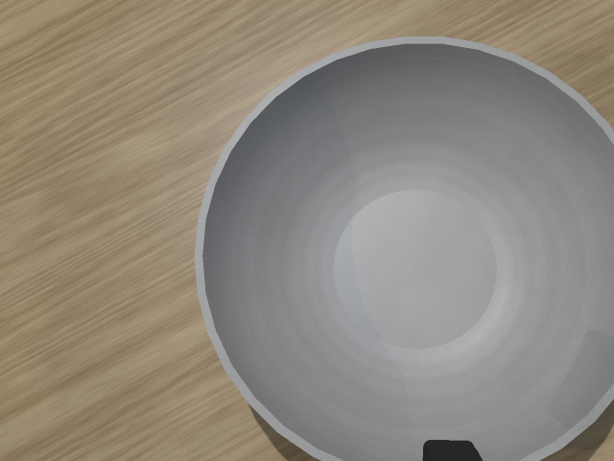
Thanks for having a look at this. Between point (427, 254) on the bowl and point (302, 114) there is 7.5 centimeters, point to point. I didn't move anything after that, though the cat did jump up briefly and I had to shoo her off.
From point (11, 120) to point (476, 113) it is 20.5 centimeters.
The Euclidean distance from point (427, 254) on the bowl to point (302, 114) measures 7.5 centimeters.
